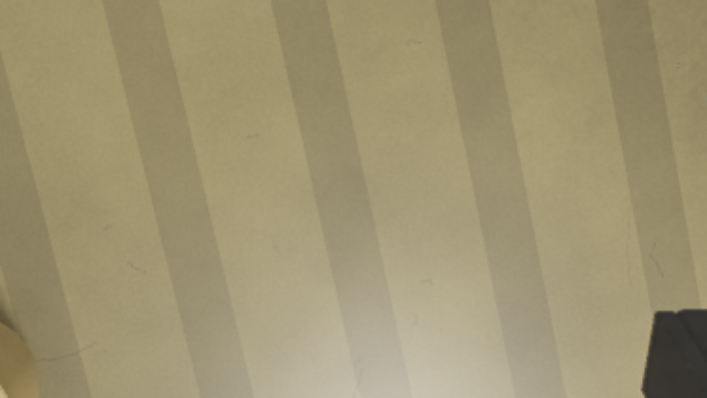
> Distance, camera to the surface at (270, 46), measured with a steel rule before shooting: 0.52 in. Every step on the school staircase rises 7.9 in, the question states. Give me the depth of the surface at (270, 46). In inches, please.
Roughly 9.6 in. The 0.52 in figure must have the wrong number or unit.
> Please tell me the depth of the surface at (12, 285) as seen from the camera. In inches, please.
about 9.6 in
